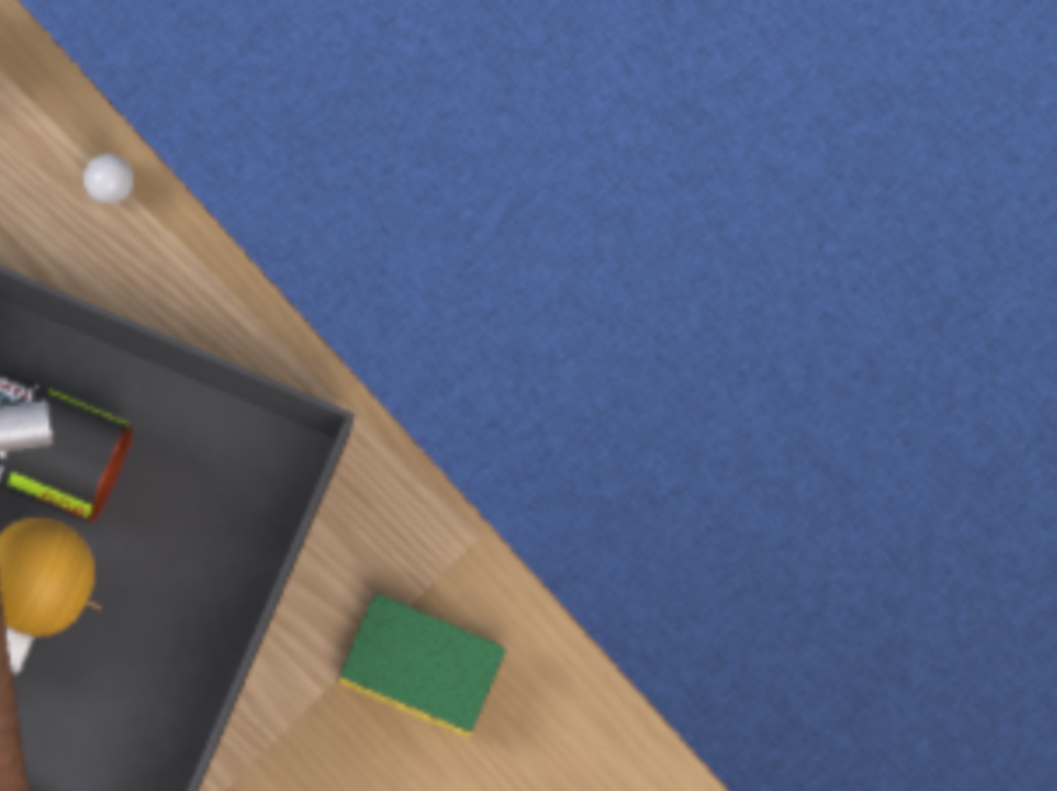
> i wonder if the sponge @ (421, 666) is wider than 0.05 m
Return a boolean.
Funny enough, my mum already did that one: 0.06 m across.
True
